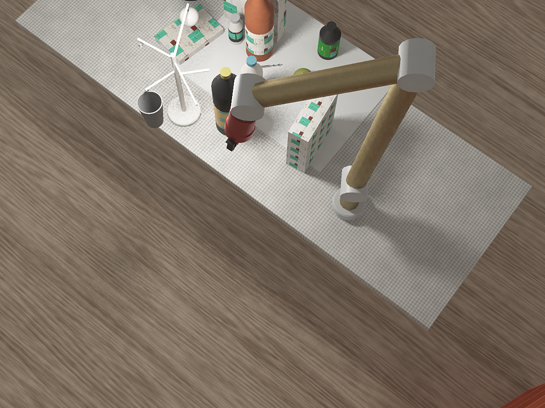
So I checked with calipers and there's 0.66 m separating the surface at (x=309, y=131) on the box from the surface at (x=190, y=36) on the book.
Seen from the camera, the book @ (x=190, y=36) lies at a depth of 2.72 m.
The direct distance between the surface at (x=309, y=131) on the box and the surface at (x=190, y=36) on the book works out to 0.66 m.
